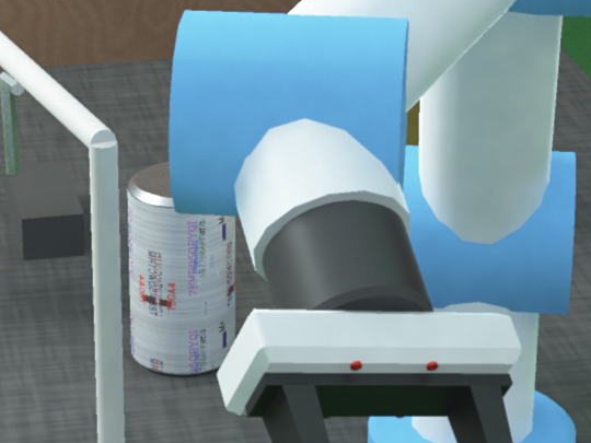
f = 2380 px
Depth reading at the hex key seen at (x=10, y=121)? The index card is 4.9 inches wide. Roughly 51.7 inches
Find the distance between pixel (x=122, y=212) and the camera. Roughly 67.3 inches
